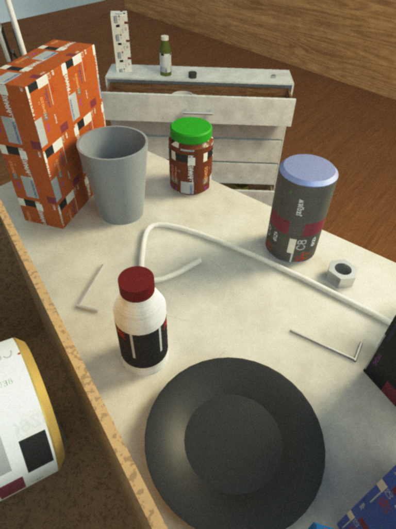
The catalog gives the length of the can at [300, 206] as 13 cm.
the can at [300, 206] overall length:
13 cm.
